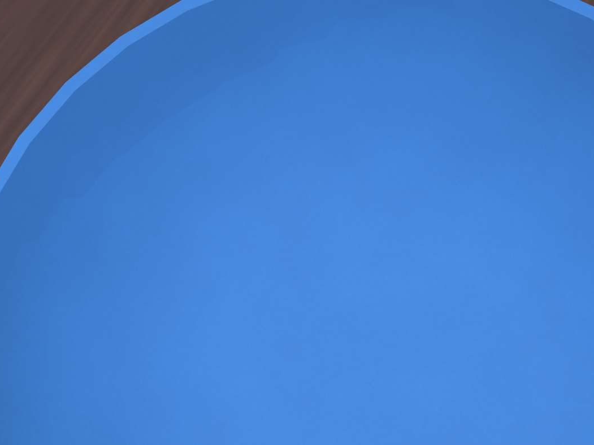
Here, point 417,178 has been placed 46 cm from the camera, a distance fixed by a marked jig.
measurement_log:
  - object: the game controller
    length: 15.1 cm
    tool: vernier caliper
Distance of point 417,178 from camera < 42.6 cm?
No.

